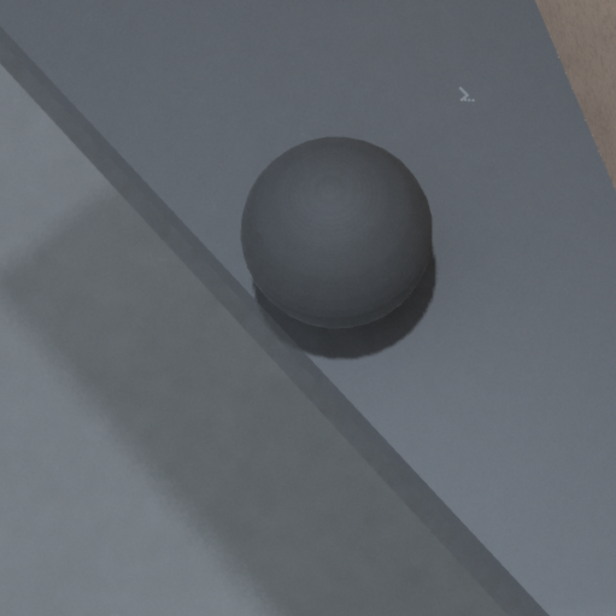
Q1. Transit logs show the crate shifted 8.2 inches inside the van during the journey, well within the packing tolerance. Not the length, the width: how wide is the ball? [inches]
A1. 1.5 inches

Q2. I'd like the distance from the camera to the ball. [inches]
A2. 10.8 inches

